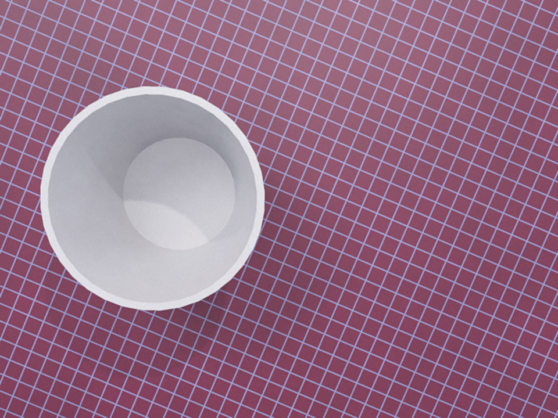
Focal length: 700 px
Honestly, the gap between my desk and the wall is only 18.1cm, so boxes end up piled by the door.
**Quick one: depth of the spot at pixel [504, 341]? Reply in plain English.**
Approximately 36.1cm.

